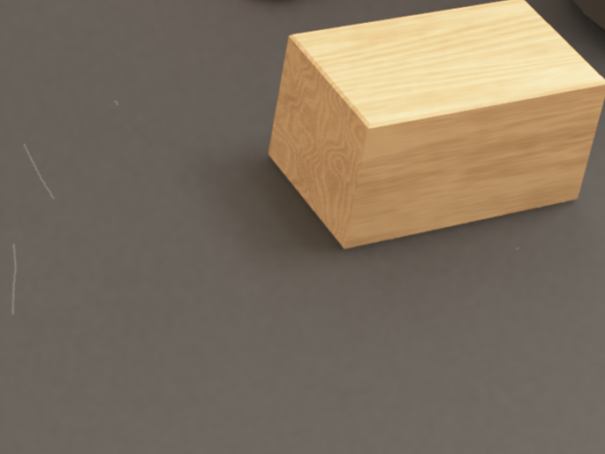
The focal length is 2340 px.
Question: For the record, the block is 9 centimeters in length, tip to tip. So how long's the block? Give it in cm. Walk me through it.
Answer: True size ≈ 9.0 cm (your figure)
No estimate is needed, so the answer is 9.0 cm.
